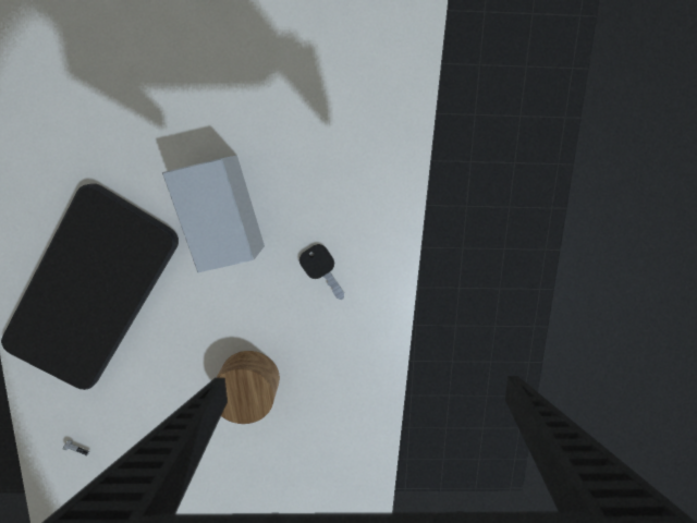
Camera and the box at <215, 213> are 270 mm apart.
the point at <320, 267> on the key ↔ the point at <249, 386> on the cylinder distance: 98 mm
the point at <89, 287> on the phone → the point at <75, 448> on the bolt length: 142 mm
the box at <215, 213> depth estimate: 270 mm
